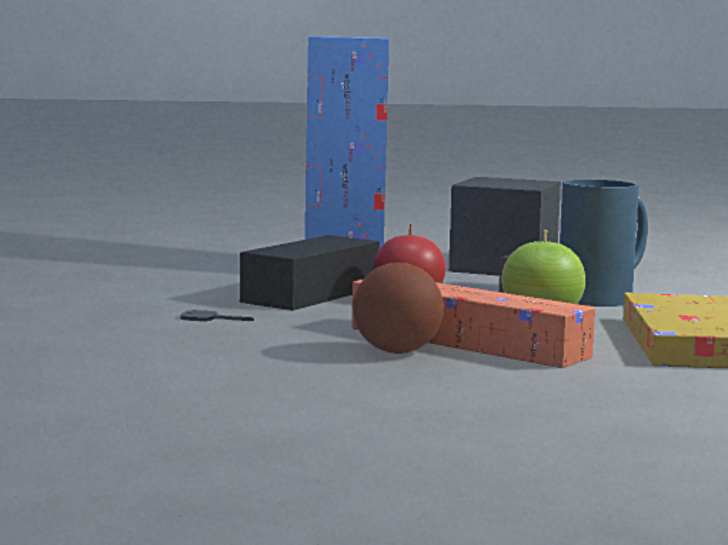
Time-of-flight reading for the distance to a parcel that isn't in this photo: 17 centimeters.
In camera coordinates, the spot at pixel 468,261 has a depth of 136 centimeters.
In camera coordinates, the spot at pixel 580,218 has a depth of 120 centimeters.
